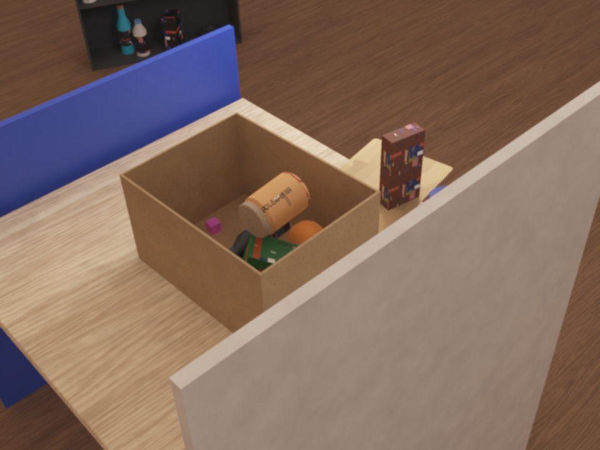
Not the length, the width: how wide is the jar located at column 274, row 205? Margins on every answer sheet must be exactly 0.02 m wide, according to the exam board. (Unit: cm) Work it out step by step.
Depth ≈ 138.8 cm
Endpoints: (261, 187), (287, 222)
Size in pixels = sqrt((287 - 261)^2 + (222 - 187)^2) = 44 px
Focal length ≈ 760 px
True size = depth * size in pixels / focal length = 138.8 * 44 / 760 = 8.0 cm
